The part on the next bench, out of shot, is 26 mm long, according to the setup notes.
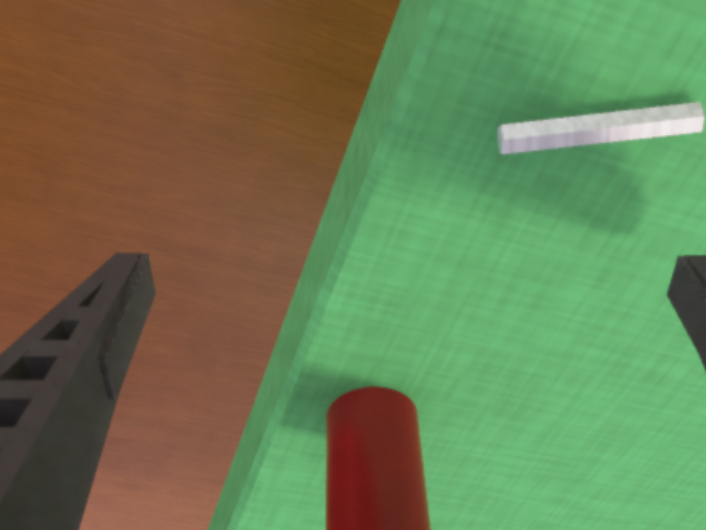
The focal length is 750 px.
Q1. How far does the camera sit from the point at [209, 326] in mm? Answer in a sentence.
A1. The camera sees the point at [209, 326] at a depth of 1029 mm.

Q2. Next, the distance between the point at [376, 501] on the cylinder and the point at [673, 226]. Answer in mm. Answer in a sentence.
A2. A string stretched from the point at [376, 501] on the cylinder to the point at [673, 226] would measure 80 mm.

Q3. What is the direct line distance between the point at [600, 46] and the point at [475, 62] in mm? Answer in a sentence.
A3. The vector from the point at [600, 46] to the point at [475, 62] has a length of 21 mm.

